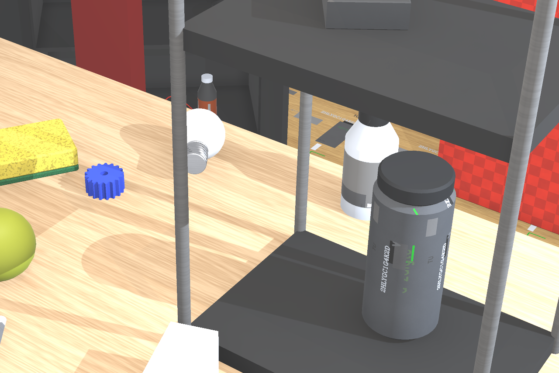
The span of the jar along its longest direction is 158 millimeters.
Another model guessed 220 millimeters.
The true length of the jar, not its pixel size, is 158 millimeters.
